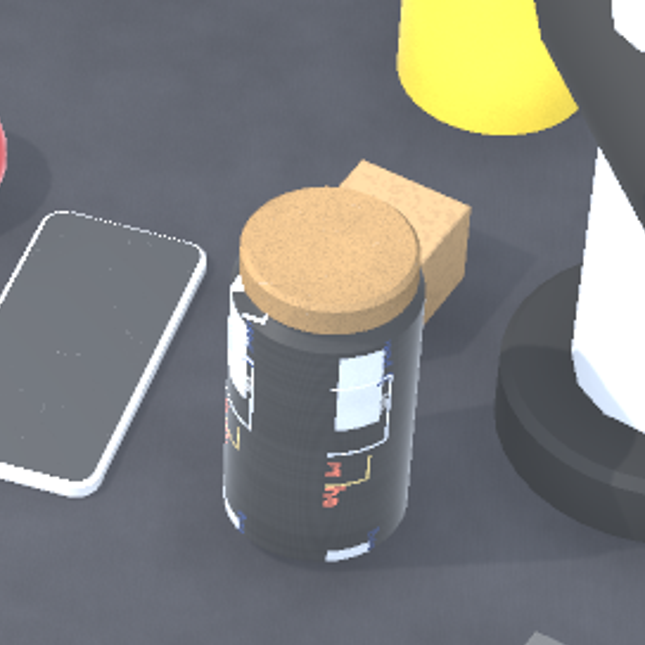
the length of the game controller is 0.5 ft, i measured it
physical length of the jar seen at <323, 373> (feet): 0.5
